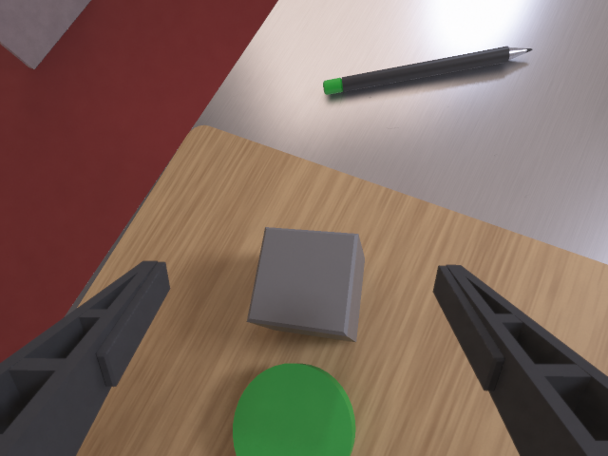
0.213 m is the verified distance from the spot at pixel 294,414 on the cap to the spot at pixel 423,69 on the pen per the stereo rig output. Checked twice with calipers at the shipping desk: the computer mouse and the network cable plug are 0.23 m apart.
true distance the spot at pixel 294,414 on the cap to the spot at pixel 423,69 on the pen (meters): 0.213
